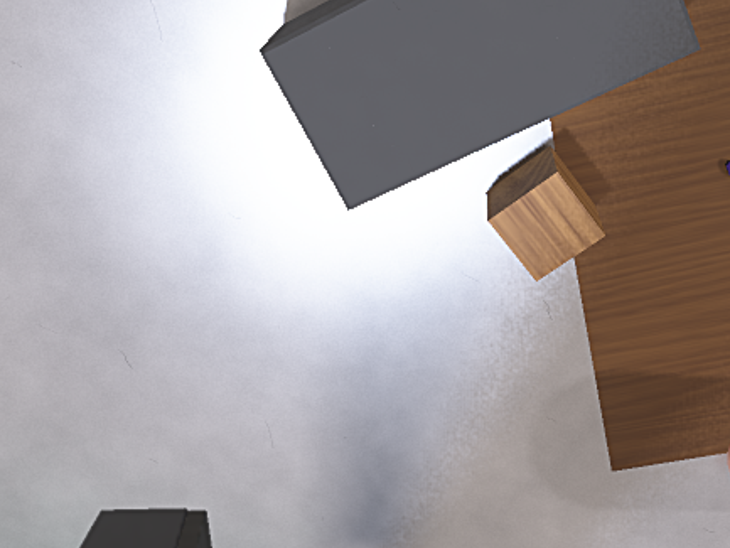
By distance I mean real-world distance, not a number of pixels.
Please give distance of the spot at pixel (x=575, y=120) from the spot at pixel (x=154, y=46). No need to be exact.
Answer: roughly 15 centimetres
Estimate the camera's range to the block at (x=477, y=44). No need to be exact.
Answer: roughly 29 centimetres
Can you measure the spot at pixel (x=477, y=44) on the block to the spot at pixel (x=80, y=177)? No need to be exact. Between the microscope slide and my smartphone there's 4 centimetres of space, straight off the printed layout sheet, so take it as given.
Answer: roughly 17 centimetres
